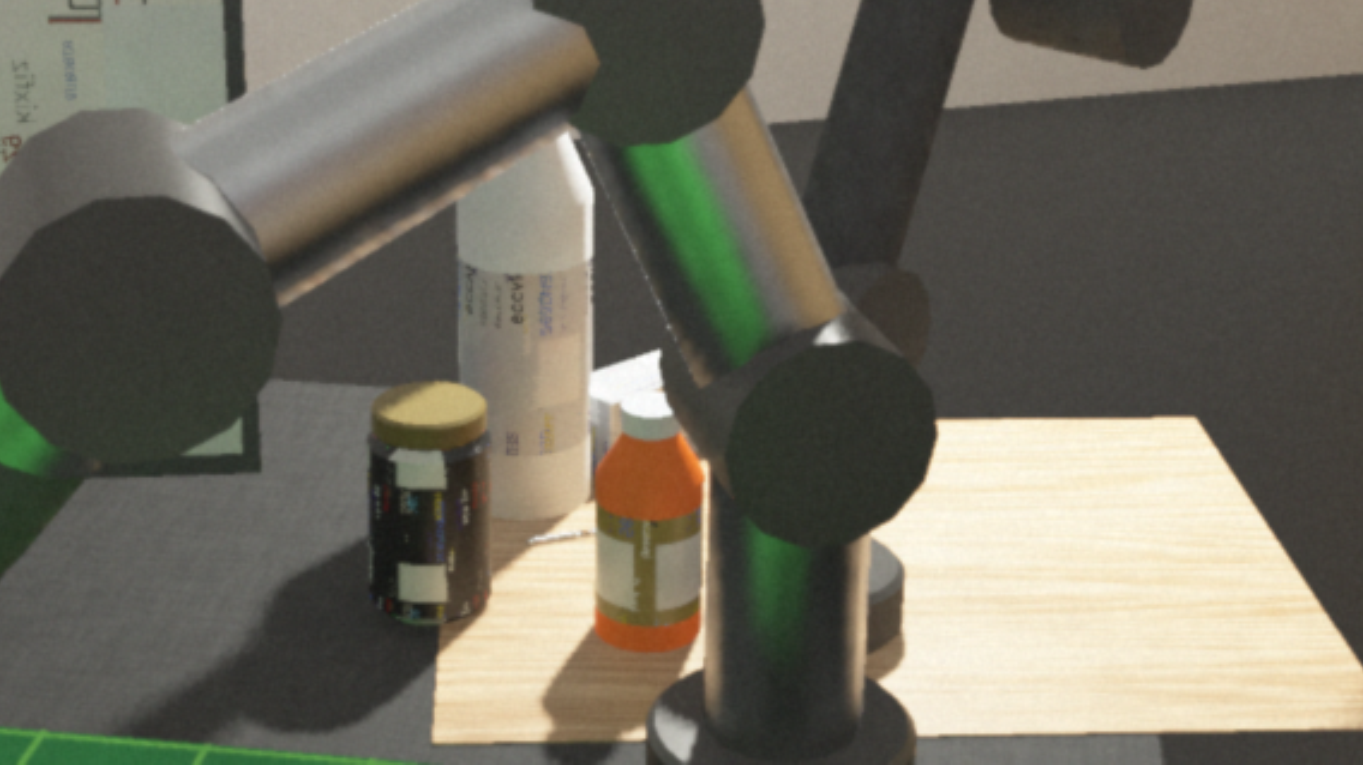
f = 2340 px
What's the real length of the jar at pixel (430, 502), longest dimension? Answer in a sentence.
Along its longest axis, the jar at pixel (430, 502) measures 12.5 cm.
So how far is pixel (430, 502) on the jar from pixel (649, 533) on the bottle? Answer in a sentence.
A straight line from pixel (430, 502) on the jar to pixel (649, 533) on the bottle would be 11.3 cm long.
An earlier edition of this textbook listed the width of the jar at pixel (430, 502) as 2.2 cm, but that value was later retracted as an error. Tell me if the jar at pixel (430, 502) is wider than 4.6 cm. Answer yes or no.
Yes
